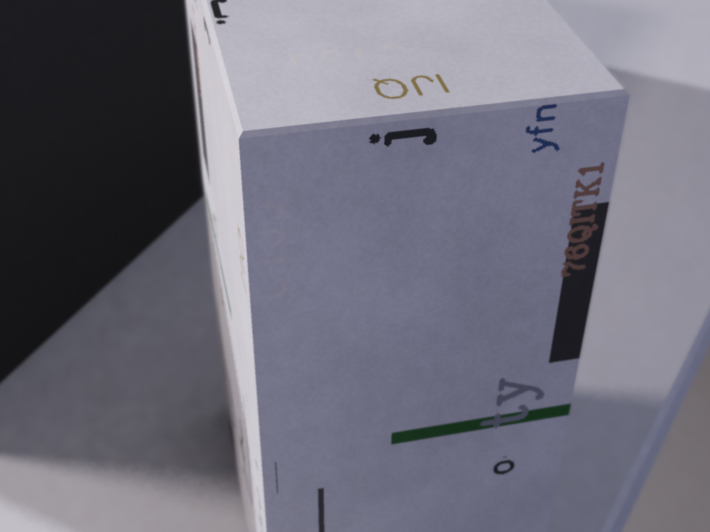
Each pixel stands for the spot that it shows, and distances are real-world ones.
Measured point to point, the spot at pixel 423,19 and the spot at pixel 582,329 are 66 millimetres apart.
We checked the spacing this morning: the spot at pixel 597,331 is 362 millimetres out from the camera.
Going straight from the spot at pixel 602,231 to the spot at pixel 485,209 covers 24 millimetres.
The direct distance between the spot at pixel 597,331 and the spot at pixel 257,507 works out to 166 millimetres.
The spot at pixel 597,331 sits 362 millimetres from the camera.
